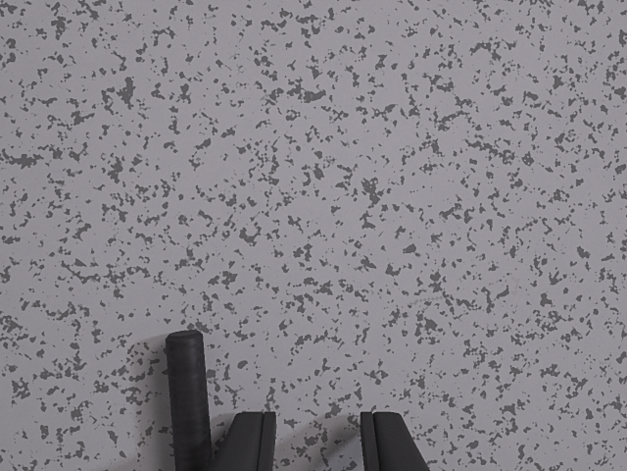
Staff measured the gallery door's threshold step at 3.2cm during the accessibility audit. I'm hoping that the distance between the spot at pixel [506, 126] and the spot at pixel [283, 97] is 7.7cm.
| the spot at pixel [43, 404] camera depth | 9.1cm |
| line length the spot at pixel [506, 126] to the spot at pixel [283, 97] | 4.6cm |
